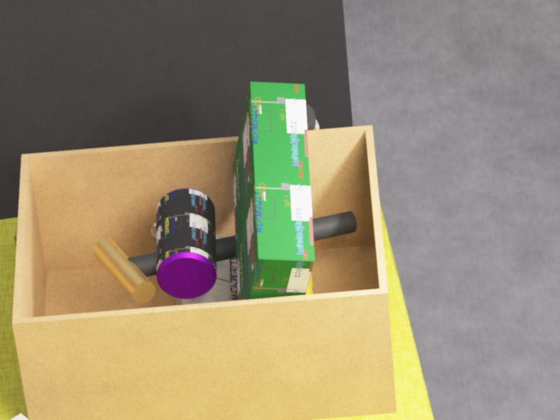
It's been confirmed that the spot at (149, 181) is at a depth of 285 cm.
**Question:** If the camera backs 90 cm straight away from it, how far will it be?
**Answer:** 375 cm

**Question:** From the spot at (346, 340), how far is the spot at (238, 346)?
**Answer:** 9 cm

